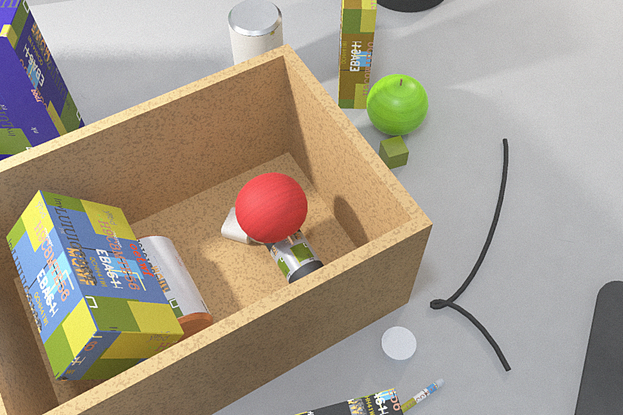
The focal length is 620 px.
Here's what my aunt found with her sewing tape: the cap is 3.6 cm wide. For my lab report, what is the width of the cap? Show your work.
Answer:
Real span = 3.6 cm (your figure)
Answer: 3.6 cm
